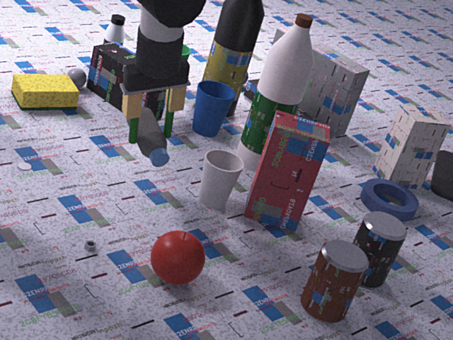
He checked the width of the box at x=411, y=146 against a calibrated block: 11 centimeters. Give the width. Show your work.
Real size: about 11.0 cm (your figure)
No estimate is needed, so the answer is 11.0 cm.
